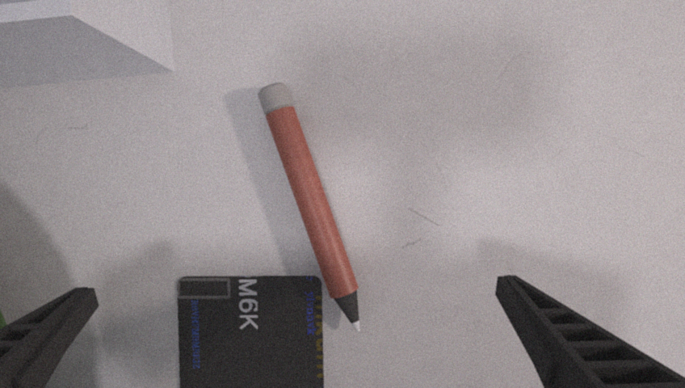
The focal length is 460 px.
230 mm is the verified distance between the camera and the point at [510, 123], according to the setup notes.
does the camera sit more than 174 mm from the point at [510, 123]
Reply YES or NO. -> YES
